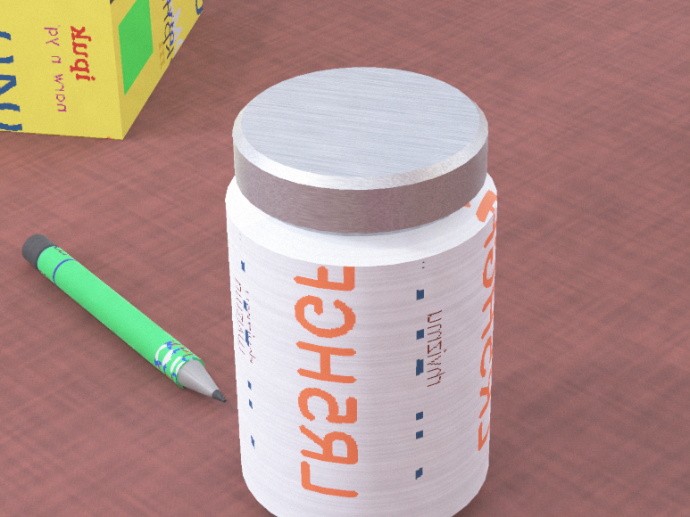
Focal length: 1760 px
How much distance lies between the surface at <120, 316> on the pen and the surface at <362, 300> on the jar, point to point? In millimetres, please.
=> about 136 millimetres
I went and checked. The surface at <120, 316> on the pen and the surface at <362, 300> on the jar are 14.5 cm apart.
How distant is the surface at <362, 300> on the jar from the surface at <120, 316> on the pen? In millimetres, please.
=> 145 millimetres
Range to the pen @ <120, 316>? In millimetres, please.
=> about 544 millimetres
